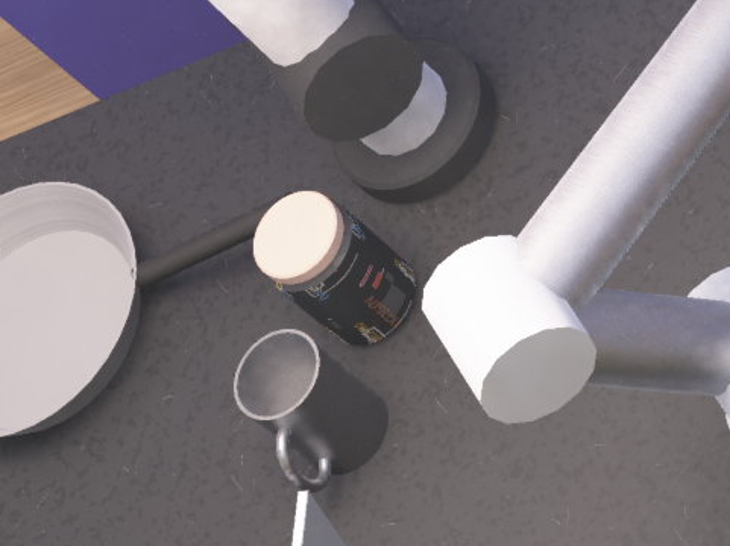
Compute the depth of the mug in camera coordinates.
~3.81 metres
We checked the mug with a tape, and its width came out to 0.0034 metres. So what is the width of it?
About 0.08 metres, going by the photo. Is 0.0034 metres a typo?
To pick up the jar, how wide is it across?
~0.08 metres
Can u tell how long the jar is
~0.15 metres
